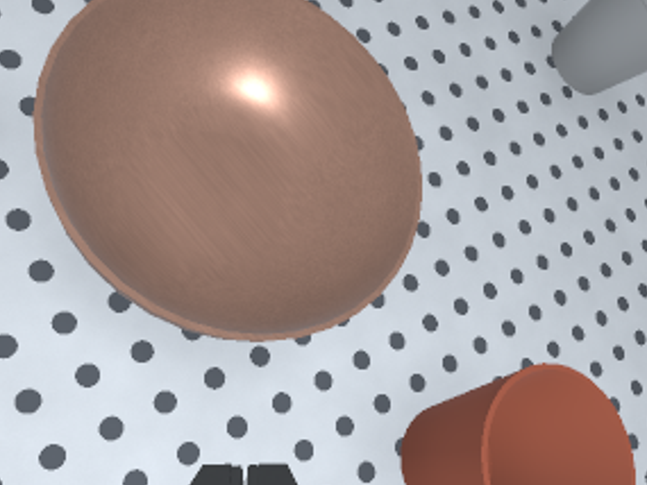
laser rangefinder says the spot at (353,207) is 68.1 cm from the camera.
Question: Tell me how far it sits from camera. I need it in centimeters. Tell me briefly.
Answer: Depth: 68.1 cm.

